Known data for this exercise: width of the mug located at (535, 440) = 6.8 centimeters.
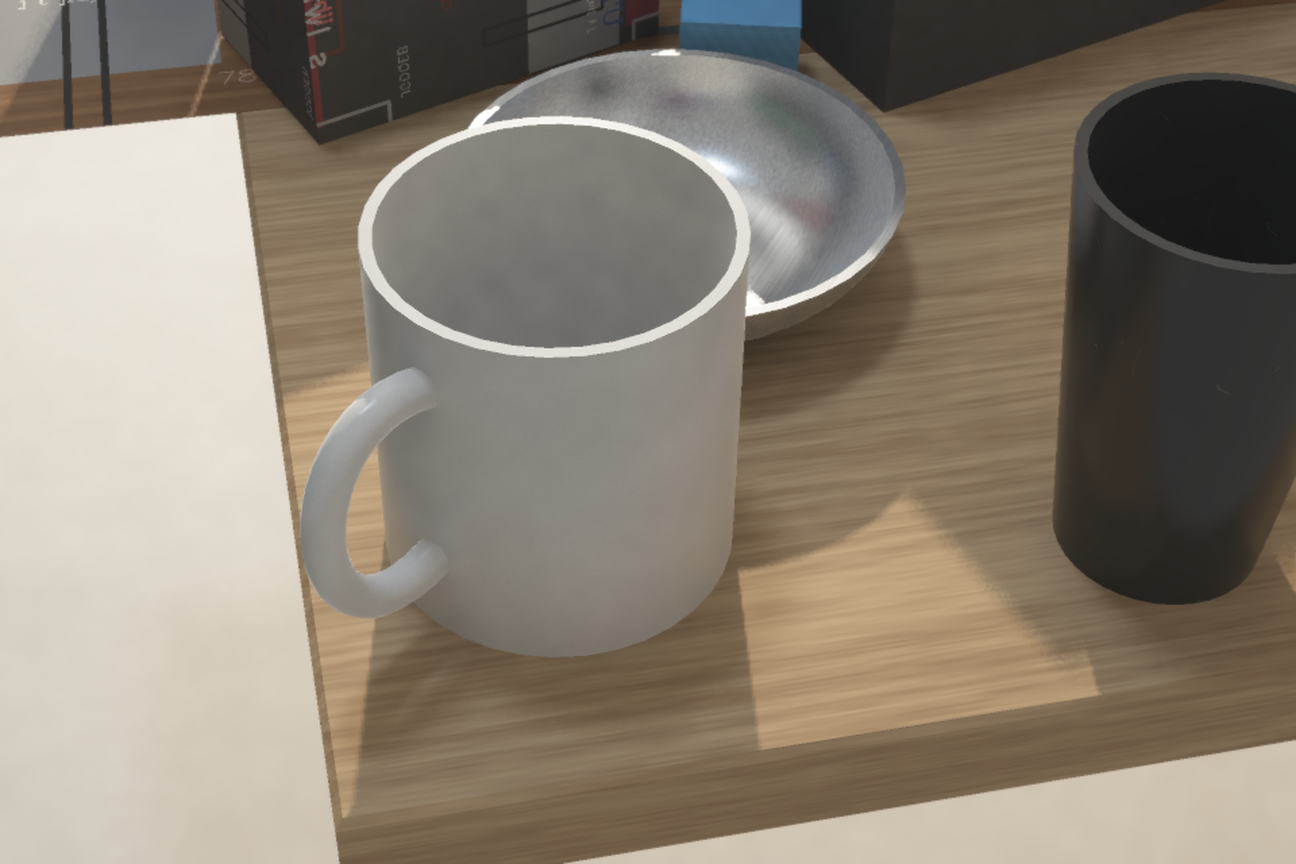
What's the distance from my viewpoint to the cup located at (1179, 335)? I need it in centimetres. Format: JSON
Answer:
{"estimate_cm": 36.7}
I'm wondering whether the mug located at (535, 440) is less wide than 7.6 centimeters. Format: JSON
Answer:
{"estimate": true}
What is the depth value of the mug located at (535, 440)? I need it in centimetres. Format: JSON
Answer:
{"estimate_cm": 36.9}
